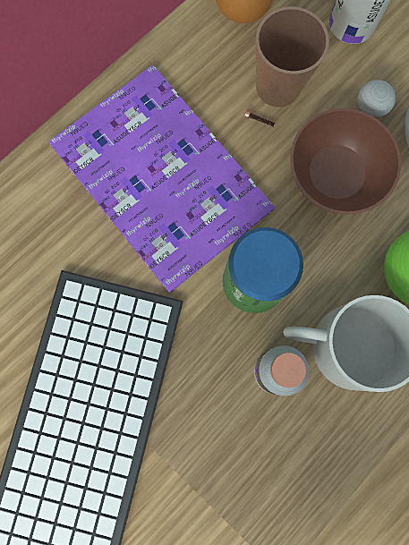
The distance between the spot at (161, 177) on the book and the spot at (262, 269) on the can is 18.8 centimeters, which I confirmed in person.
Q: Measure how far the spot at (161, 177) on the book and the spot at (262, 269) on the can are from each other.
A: 18.8 centimeters
